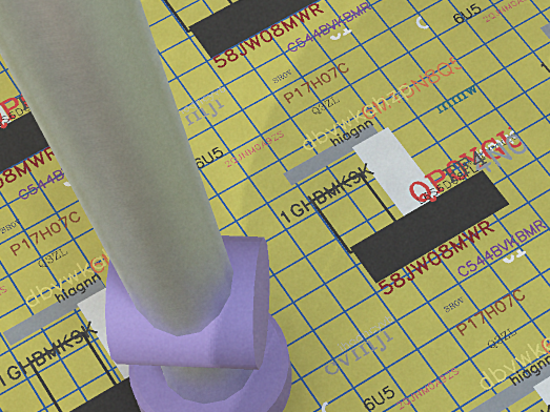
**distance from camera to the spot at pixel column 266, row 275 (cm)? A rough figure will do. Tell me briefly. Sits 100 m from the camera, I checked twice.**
100 m can't be right. It looks like about 101 cm.

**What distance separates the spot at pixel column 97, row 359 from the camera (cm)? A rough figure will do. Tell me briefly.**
Estimated at 112 cm.

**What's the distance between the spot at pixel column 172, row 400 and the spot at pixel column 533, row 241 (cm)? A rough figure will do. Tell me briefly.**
They're about 27 cm apart.

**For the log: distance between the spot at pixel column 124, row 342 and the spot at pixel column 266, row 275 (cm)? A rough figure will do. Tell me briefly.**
Close to 10 cm.

